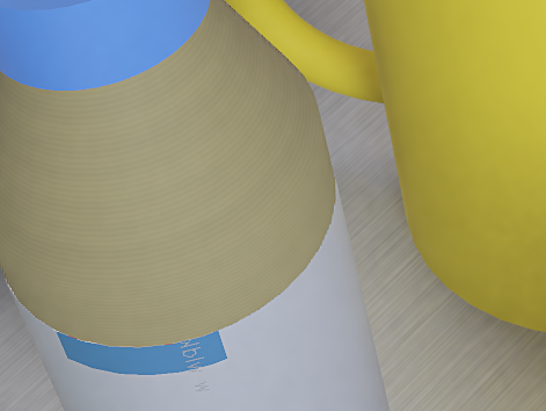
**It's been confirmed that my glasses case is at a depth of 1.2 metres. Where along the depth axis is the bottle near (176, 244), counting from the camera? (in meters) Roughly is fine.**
0.22 metres

